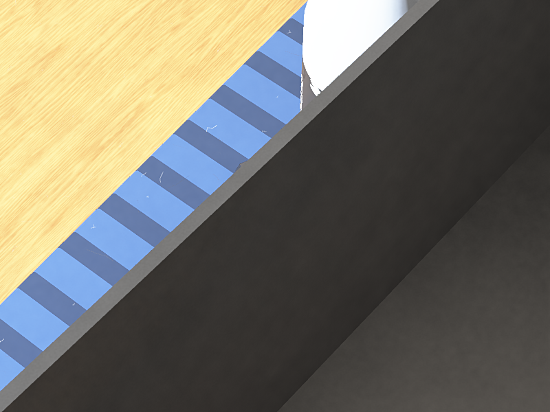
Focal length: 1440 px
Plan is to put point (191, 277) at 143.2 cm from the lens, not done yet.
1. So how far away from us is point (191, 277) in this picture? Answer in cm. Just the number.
48.1
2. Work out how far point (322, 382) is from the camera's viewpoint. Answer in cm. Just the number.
66.9
